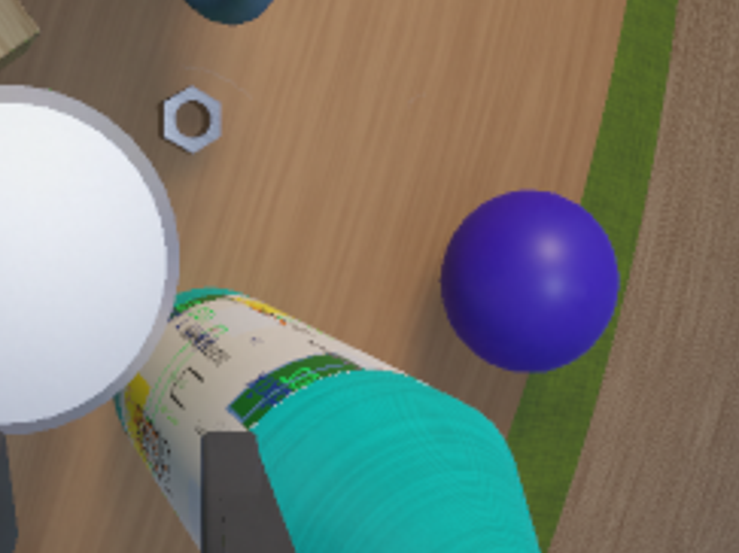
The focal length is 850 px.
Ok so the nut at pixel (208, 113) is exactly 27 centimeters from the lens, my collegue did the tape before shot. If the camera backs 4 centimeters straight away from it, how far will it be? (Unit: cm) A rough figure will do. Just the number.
31
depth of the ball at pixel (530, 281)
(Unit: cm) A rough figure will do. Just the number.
28
